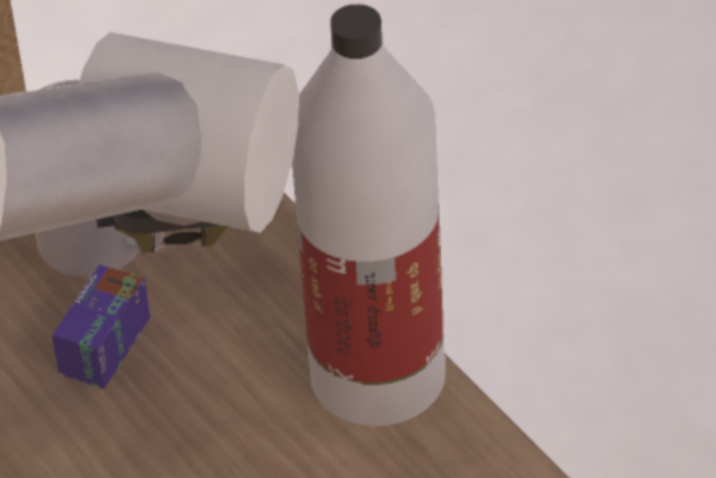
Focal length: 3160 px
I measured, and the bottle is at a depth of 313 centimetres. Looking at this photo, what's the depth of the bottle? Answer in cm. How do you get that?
Distance from the camera = 313.0 cm (from the question)
Answer: 313.0 cm
